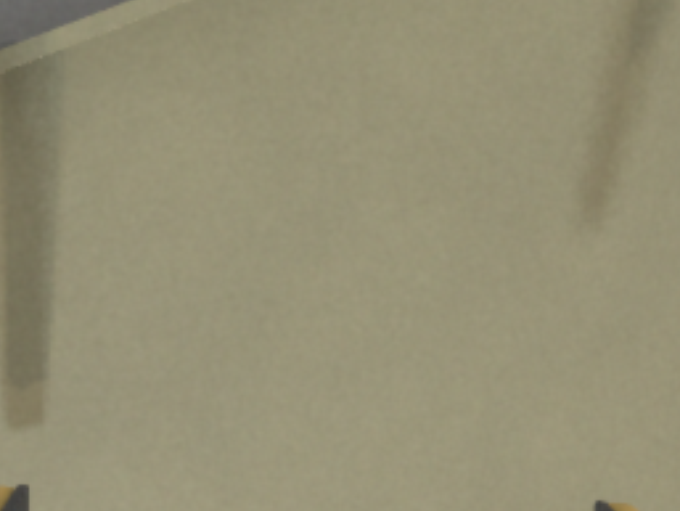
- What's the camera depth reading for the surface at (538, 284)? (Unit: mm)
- about 162 millimeters
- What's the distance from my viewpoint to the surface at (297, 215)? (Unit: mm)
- about 144 millimeters
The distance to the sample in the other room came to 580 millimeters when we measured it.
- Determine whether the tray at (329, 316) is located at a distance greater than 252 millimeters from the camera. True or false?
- false
